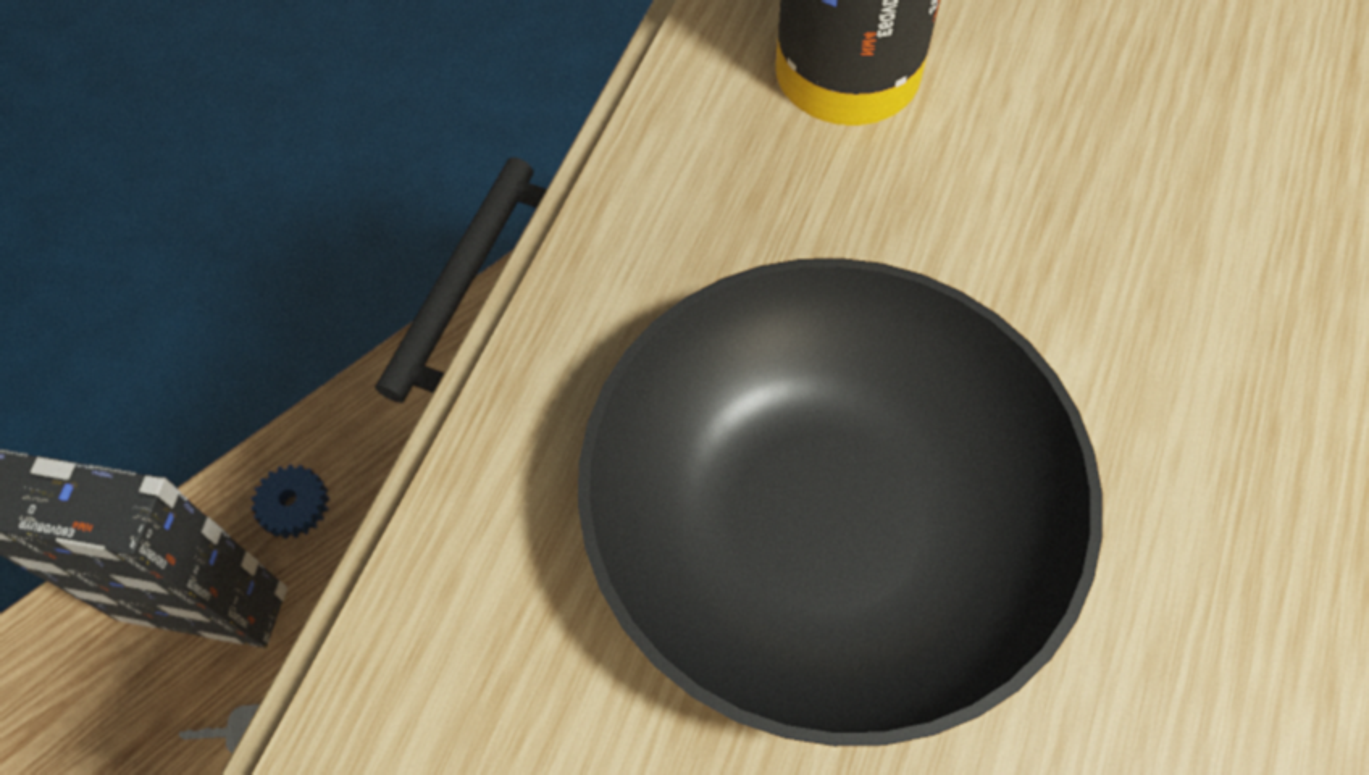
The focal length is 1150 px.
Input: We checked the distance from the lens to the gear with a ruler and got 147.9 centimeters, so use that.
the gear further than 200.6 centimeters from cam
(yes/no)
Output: No.
